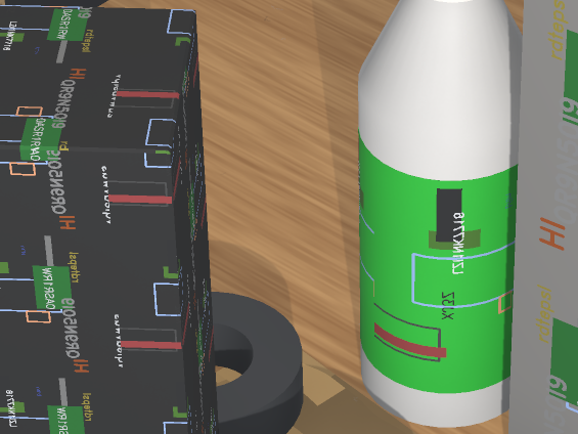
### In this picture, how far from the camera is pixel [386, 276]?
86.2 cm

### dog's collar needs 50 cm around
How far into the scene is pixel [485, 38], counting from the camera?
81.2 cm

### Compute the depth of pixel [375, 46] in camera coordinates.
83.3 cm

